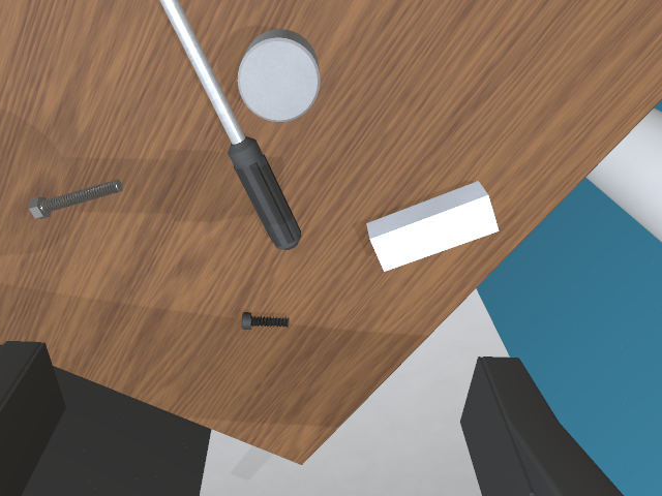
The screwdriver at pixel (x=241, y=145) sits 0.22 m from the camera.
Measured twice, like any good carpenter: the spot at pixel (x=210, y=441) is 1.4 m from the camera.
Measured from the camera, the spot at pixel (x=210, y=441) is 1.4 m away.
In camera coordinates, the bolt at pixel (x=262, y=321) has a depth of 0.27 m.
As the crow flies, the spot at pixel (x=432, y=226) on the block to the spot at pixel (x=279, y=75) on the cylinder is 0.1 m.
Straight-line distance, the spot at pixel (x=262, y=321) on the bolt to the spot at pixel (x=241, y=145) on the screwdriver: 0.1 m.
